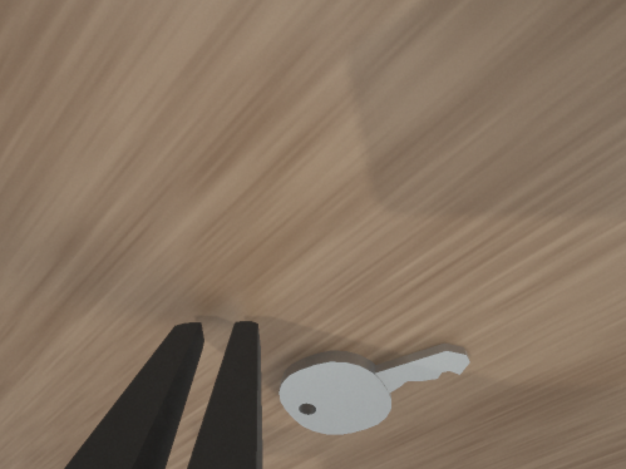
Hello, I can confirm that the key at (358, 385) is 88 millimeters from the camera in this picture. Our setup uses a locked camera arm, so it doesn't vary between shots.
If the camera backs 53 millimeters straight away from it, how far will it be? 141 millimeters
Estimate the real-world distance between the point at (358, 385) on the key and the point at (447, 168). about 49 millimeters
